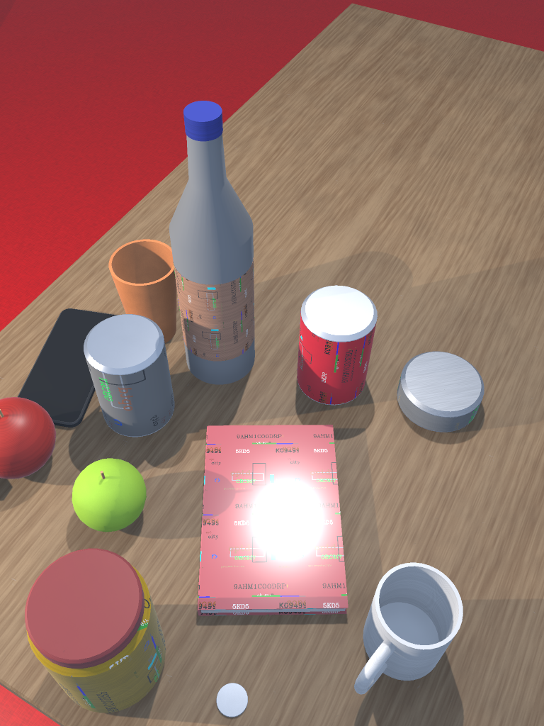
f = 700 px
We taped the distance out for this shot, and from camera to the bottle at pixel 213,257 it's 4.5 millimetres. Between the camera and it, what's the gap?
About 613 millimetres, going by the photo. Is 4.5 millimetres a typo?
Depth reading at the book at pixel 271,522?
around 638 millimetres
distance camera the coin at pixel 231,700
around 555 millimetres
